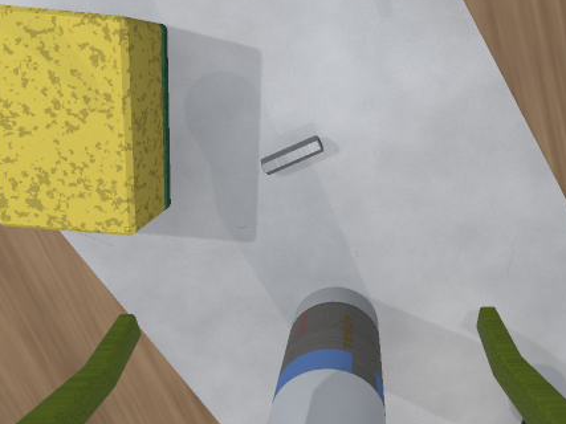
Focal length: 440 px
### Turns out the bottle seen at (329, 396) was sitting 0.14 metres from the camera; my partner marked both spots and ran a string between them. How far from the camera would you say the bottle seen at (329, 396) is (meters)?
0.14

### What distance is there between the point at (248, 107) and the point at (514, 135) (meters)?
0.111

